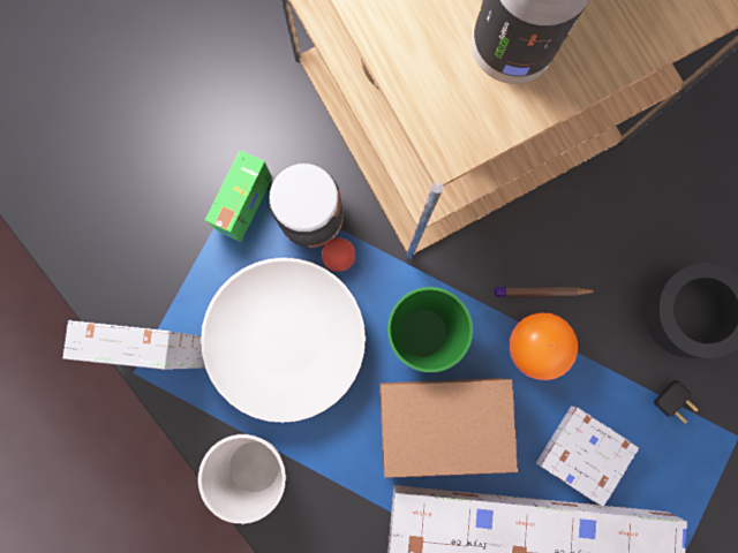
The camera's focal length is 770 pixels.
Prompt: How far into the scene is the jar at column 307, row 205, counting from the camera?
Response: 81.4 centimeters

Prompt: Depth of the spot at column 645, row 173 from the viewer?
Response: 93.6 centimeters

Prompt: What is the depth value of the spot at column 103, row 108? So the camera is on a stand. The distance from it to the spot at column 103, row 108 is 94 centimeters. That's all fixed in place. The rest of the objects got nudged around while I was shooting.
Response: 94 centimeters

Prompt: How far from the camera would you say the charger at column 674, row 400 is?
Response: 88.7 centimeters

